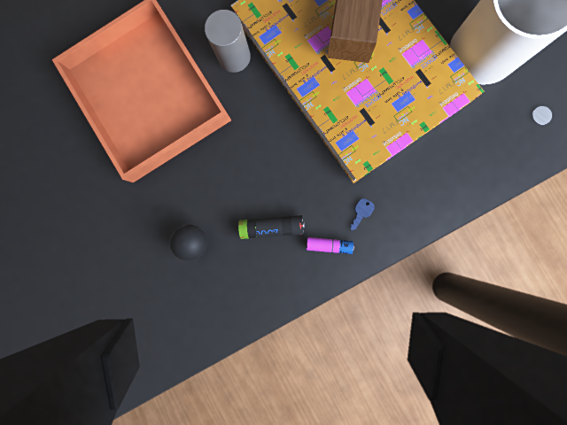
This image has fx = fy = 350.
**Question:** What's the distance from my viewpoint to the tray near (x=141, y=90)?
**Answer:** Approximately 41.6 centimeters.

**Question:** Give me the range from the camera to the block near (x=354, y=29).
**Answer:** Approximately 34 centimeters.

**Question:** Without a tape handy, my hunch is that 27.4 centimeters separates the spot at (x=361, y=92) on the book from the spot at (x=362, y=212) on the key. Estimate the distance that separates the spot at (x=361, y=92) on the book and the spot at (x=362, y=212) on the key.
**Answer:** Approximately 12.9 centimeters.

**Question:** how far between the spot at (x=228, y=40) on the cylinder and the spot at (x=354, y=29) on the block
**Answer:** Approximately 12.5 centimeters.

